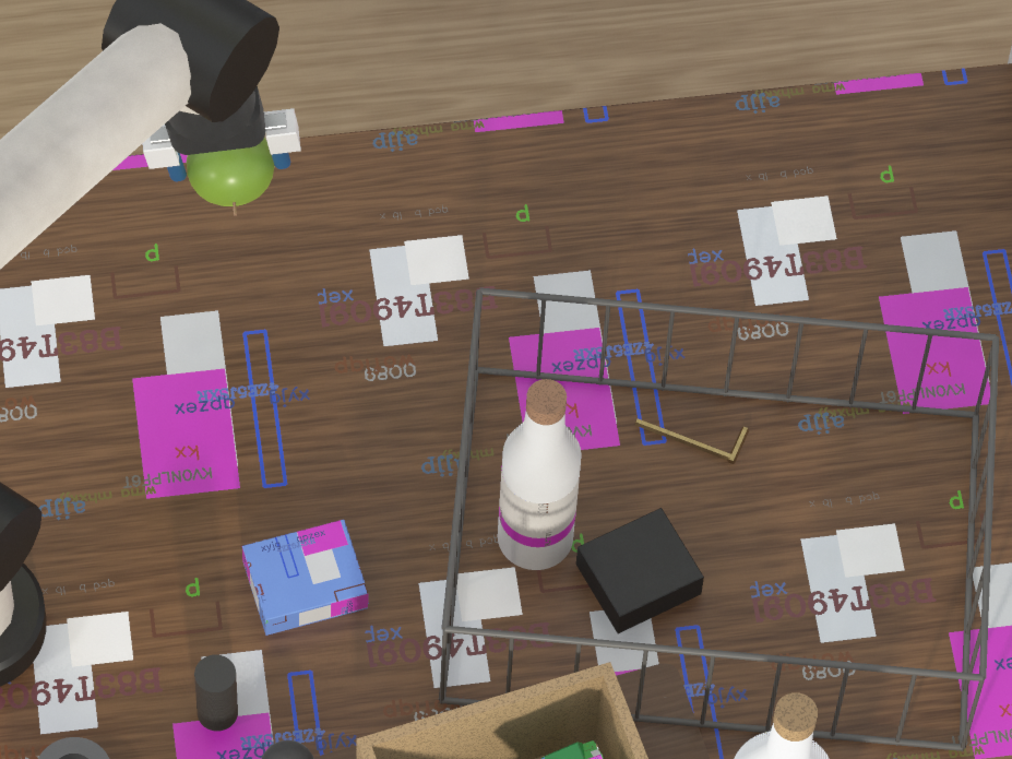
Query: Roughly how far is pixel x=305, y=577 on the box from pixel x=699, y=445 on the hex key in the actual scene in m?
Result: 0.34 m
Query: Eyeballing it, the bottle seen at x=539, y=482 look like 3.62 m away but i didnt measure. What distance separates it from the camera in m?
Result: 3.46 m
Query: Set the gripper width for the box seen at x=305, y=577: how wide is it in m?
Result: 0.08 m
